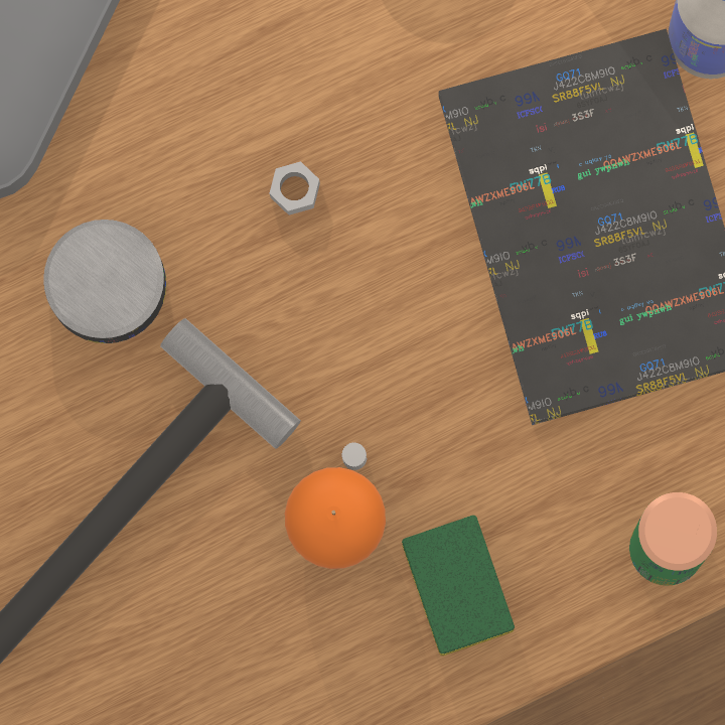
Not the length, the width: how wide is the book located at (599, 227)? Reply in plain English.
That'd be about 0.6 ft.
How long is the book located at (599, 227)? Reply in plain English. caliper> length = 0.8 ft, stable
According to the information above, 0.8 ft.
